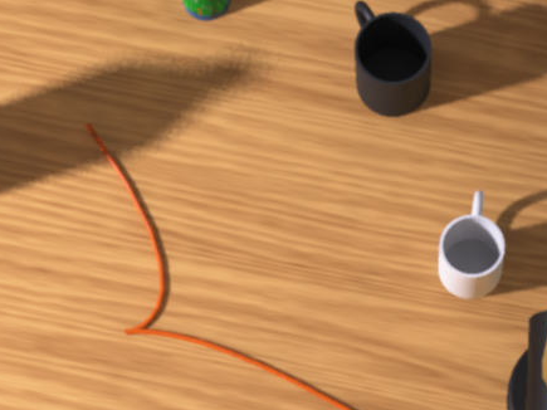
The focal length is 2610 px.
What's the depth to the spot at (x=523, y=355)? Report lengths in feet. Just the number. 8.7
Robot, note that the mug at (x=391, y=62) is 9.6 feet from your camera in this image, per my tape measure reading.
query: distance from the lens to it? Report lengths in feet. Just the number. 9.6
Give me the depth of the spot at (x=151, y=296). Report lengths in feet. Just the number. 9.4
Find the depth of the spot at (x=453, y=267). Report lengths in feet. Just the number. 9.4
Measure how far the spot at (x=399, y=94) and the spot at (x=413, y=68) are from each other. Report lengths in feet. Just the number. 0.3
